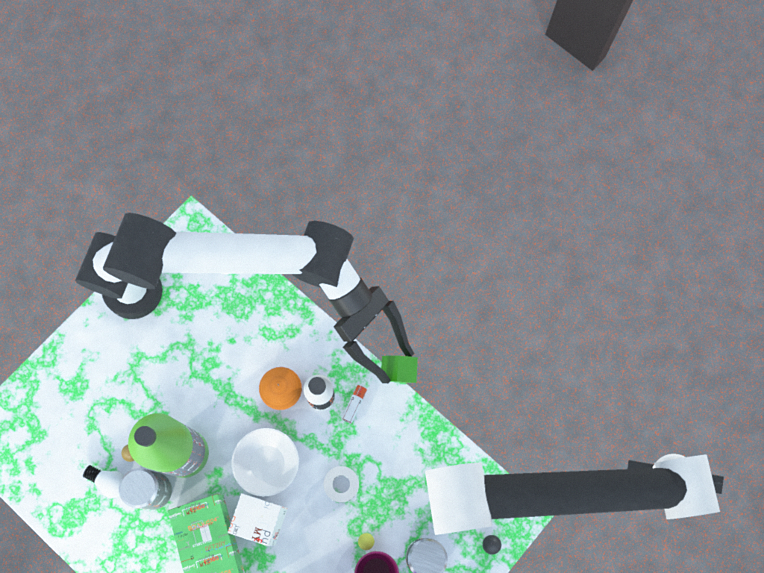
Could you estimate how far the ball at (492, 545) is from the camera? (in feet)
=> about 5.3 feet
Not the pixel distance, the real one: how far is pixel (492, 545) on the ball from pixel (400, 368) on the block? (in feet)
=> about 1.1 feet
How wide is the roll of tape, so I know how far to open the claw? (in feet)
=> about 0.2 feet
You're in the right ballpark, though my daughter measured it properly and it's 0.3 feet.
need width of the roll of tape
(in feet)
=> 0.3 feet
